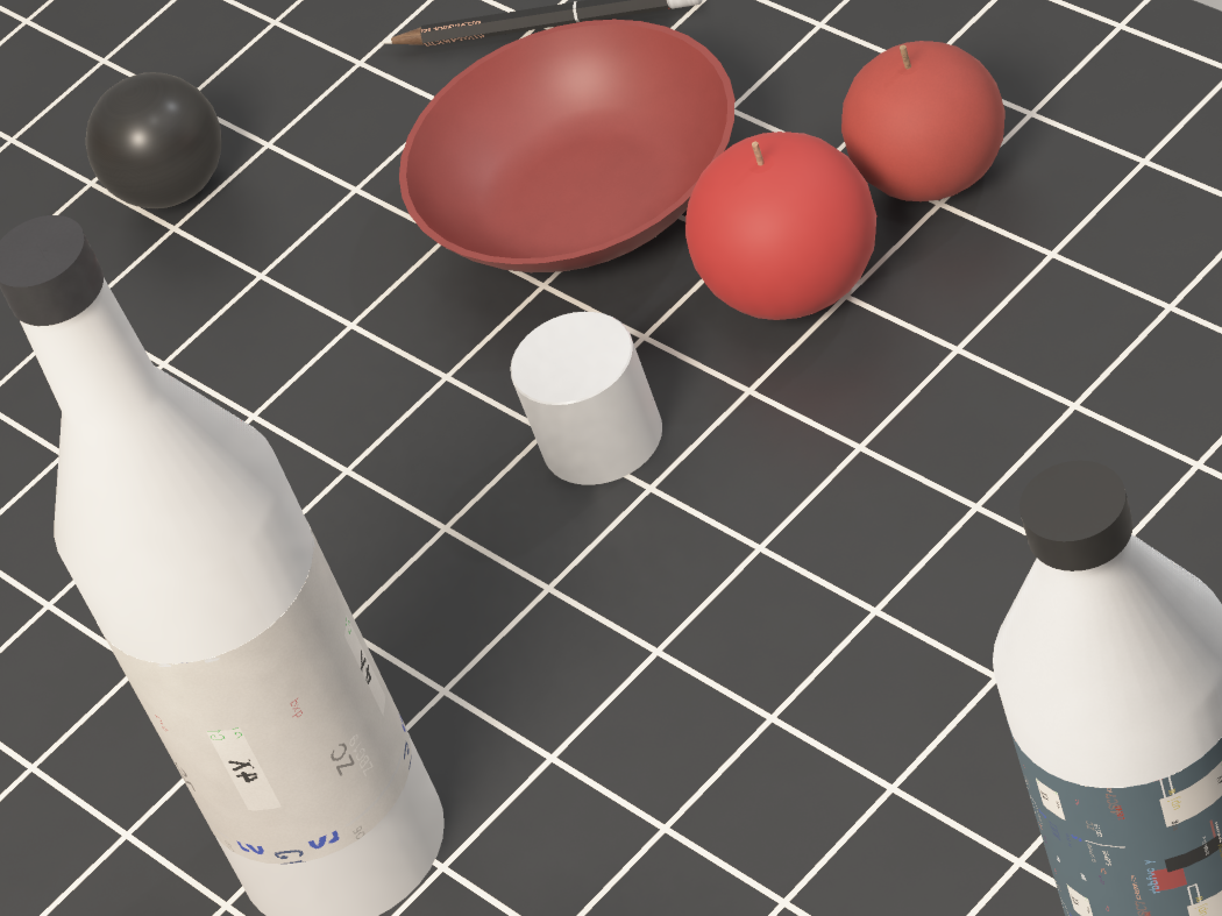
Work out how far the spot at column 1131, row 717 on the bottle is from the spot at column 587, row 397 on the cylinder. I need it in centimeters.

35.6 cm.

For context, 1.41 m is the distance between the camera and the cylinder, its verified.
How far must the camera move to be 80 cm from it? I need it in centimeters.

61 cm.

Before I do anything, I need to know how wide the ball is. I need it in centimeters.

5.5 cm.

